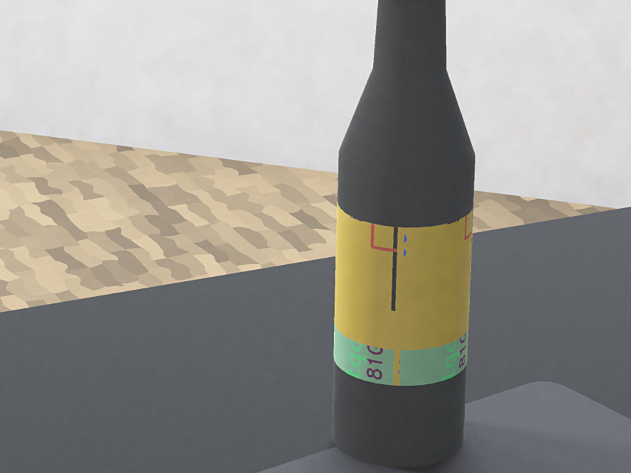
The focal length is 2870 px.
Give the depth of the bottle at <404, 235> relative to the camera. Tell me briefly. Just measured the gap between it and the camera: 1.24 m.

The camera is 1.24 m from the bottle at <404, 235>.

